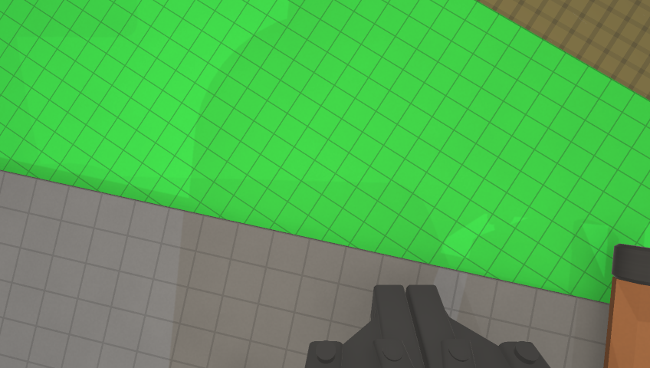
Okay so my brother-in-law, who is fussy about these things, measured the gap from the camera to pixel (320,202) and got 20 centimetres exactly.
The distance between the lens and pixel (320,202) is 20 centimetres.
